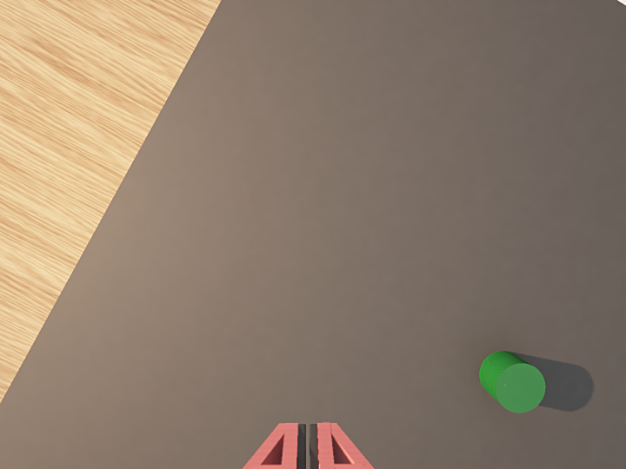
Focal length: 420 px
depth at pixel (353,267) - 0.201 metres.
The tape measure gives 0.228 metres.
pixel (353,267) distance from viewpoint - 0.228 metres.
